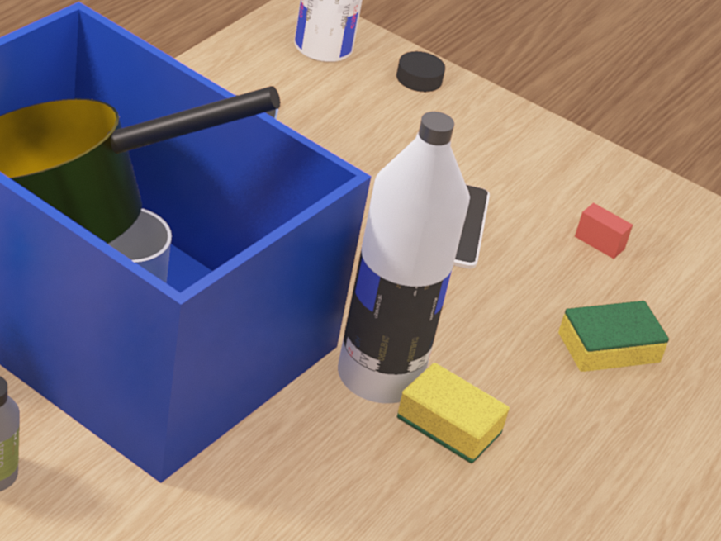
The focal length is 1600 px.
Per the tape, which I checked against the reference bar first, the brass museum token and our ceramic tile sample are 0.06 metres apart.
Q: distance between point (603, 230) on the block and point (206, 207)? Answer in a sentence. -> Measured point to point, point (603, 230) on the block and point (206, 207) are 0.46 metres apart.
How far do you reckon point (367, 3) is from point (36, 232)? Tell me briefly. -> Straight-line distance, point (367, 3) to point (36, 232): 2.14 metres.
